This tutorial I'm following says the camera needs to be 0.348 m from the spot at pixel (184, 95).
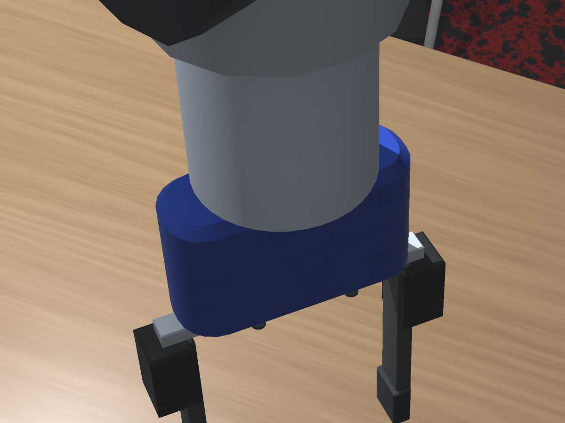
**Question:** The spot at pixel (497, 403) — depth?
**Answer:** Approximately 0.829 m.

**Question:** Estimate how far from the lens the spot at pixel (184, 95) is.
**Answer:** Approximately 0.387 m.

